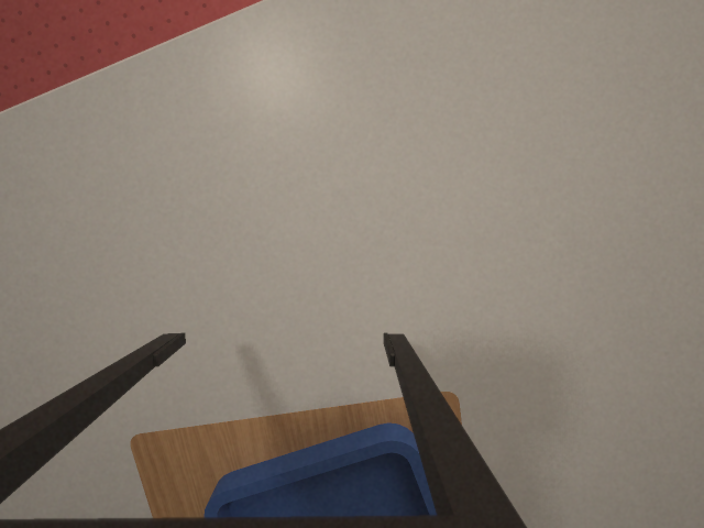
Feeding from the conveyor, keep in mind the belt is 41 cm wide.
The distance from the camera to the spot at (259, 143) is 19 cm.
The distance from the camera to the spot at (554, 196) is 19.3 cm.
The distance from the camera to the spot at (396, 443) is 20.5 cm.
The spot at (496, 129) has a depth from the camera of 18.7 cm.
